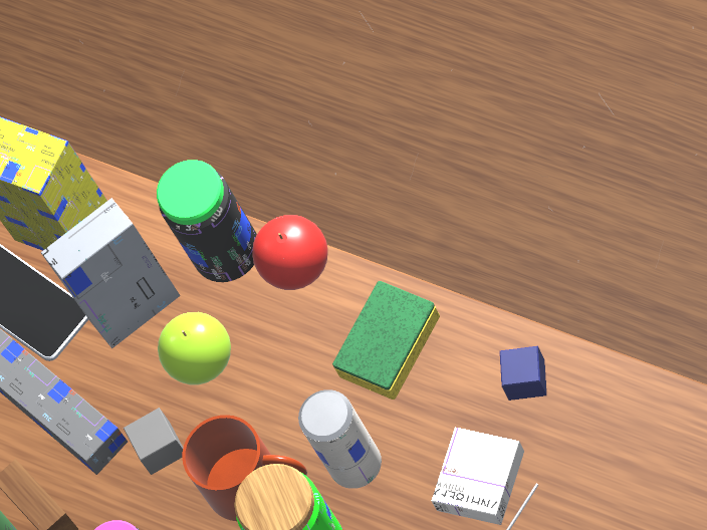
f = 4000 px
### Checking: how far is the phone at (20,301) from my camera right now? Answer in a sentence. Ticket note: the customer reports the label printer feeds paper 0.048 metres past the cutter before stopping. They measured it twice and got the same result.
I'd estimate 4.07 metres.

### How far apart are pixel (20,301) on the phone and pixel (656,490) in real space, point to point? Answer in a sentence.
I'd say 0.69 metres.

